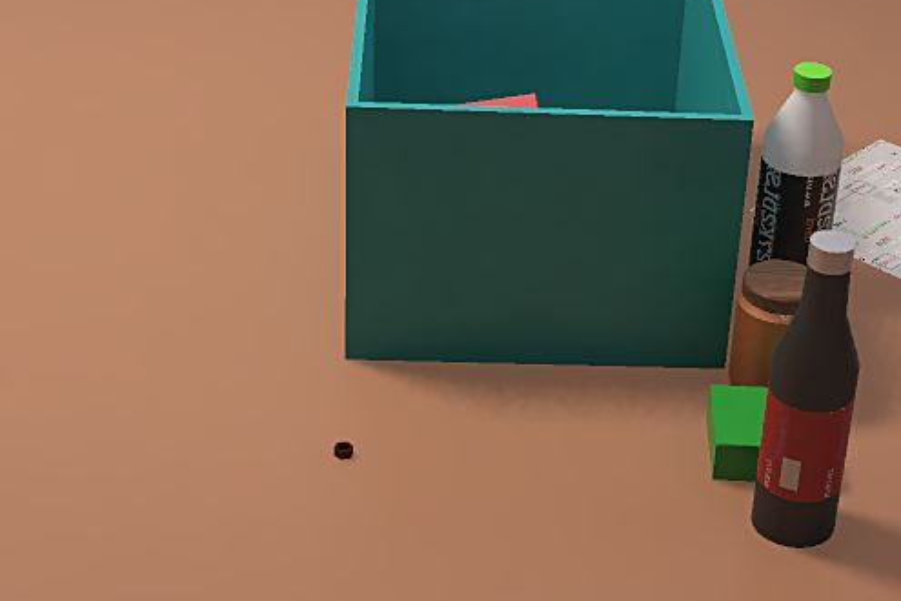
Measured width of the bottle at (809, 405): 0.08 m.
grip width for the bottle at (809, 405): 0.08 m
